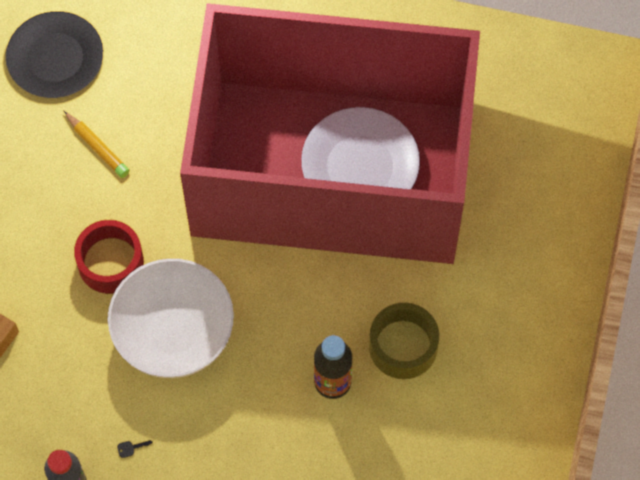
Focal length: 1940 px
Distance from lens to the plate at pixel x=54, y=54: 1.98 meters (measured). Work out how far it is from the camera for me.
1.98 meters
